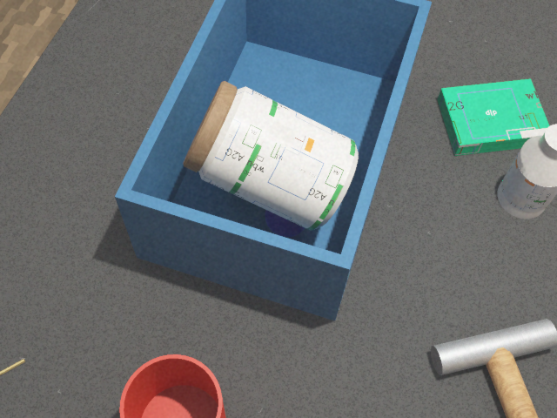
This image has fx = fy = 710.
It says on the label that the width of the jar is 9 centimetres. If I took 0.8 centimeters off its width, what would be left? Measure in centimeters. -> 8.2 centimeters
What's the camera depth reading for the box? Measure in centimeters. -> 79.6 centimeters
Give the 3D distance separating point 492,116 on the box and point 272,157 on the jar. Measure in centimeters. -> 31.6 centimeters
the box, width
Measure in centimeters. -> 11.2 centimeters
